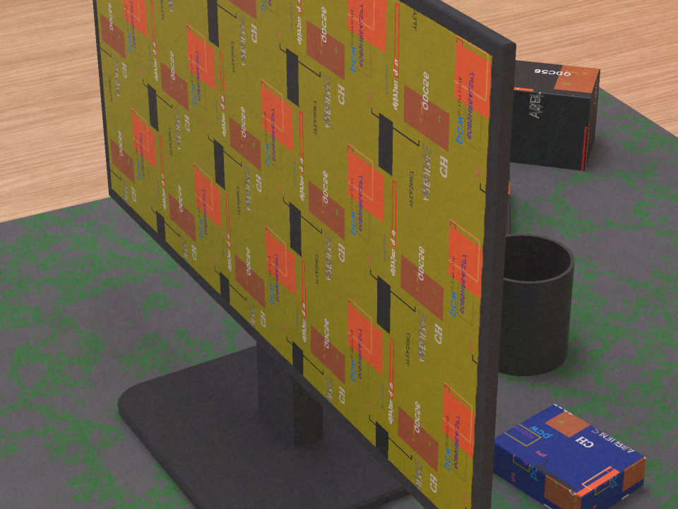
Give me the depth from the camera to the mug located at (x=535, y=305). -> Maybe 1297 mm.
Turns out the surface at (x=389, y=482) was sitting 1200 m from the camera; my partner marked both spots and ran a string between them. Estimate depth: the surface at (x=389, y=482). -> About 1198 mm, going by the photo. Is 1200 m a typo?
